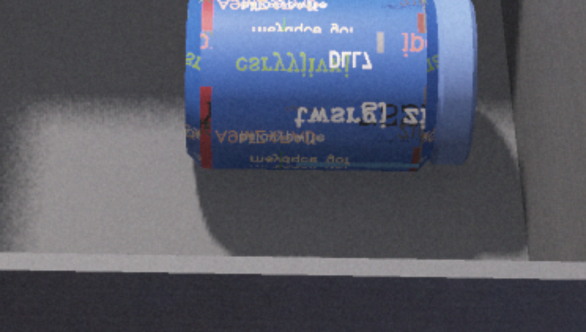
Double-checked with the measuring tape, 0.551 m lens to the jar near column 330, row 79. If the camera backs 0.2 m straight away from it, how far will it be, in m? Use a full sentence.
That comes to 0.751 m.

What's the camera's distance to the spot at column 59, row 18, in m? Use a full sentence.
The spot at column 59, row 18 sits 0.638 m from the camera.

